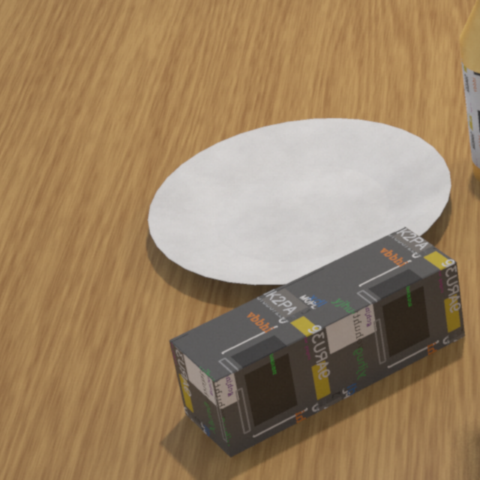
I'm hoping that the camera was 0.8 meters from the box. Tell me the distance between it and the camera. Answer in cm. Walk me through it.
True span ≈ 9.5 cm
Opposite edges: (292, 281), (350, 395)
Apparent span = √((350 − 292)² + (395 − 281)²) = 128 px
Focal length ≈ 1830 px
Distance from the camera = focal length × true span ÷ apparent span = 1830 × 9.5 ÷ 128 = 135.8 cm
